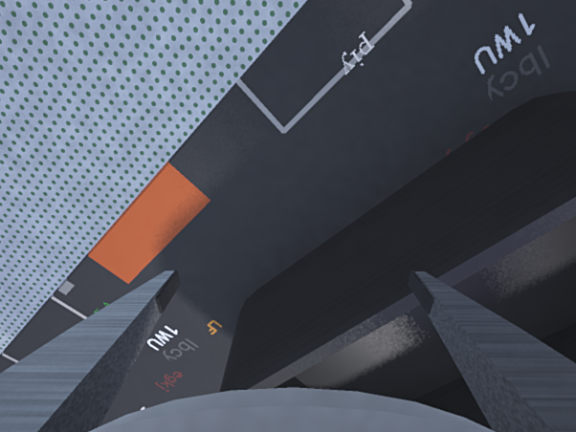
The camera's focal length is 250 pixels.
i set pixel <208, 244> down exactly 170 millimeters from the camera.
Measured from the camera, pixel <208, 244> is 170 millimeters away.
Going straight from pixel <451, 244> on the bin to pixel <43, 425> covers 120 millimeters.
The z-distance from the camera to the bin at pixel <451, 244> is 98 millimeters.
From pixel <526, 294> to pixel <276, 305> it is 183 millimeters.
